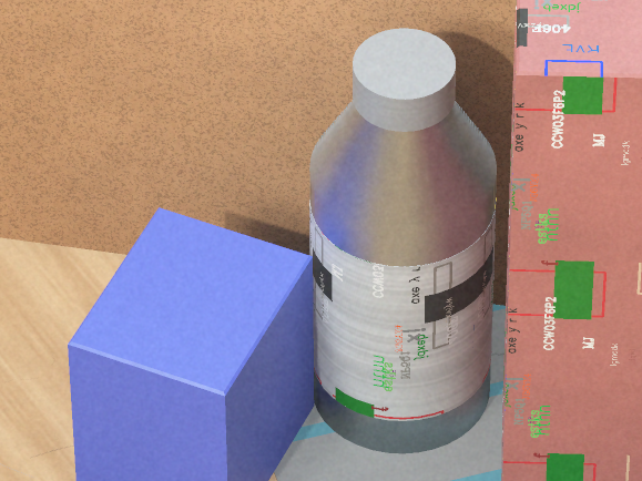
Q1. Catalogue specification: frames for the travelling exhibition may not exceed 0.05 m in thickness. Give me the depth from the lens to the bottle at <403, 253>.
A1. 1.41 m

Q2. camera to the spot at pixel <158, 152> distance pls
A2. 1.49 m

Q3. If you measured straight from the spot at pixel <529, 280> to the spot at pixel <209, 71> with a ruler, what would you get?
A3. 0.16 m

